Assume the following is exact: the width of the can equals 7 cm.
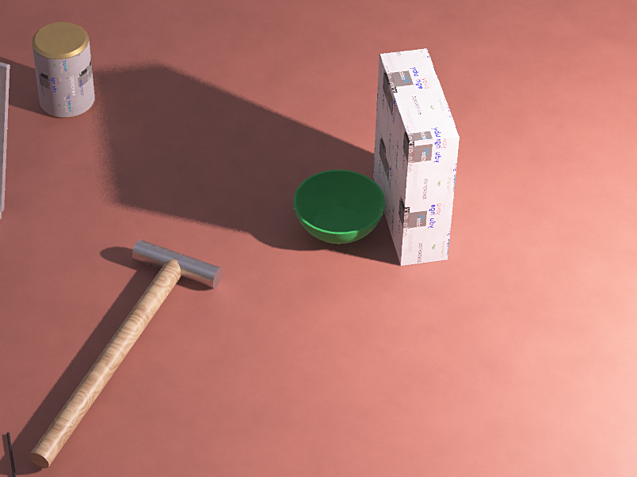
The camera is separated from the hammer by 200 cm.
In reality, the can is 7 cm wide.
